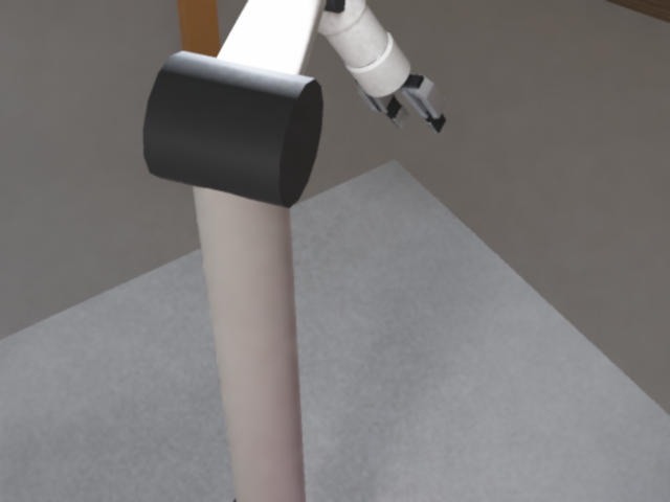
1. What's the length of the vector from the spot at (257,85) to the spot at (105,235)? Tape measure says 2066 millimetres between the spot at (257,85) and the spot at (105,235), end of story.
2066 millimetres
